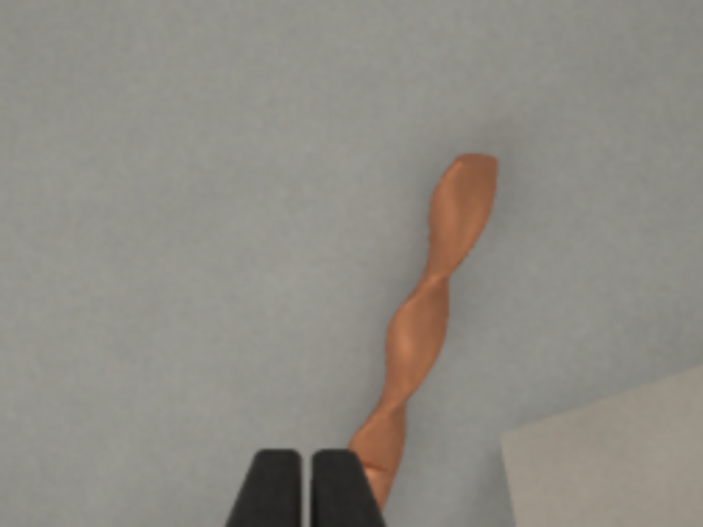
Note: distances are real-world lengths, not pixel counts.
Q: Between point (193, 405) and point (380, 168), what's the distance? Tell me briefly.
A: Looks like 1.6 inches.
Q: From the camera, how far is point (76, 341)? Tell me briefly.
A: Approximately 6.5 inches.
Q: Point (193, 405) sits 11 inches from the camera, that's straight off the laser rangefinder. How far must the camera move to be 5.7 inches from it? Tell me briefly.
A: It works out to 5.3 inches.
